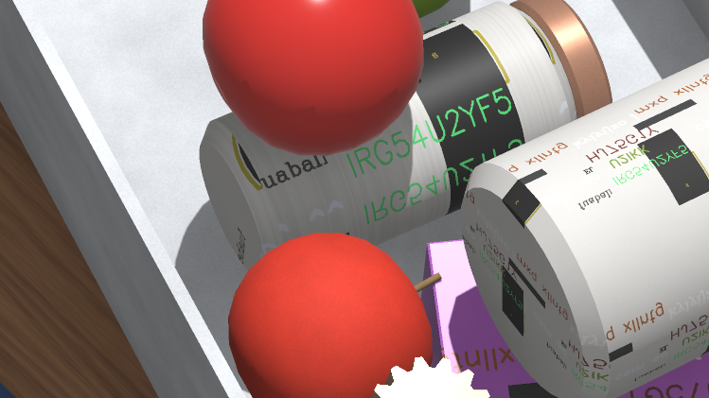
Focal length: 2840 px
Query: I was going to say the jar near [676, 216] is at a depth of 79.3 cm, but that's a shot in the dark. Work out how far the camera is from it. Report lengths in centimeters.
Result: ~90 cm.
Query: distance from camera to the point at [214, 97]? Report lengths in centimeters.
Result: ~110.1 cm.
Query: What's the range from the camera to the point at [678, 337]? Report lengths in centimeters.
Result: ~91.1 cm.
